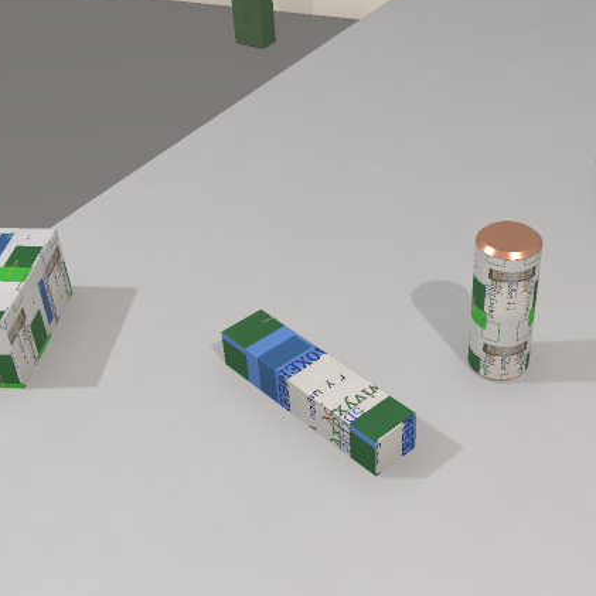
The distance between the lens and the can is 774 millimeters.
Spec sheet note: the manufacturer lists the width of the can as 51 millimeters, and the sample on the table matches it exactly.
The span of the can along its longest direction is 138 millimeters.
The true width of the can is 51 millimeters.
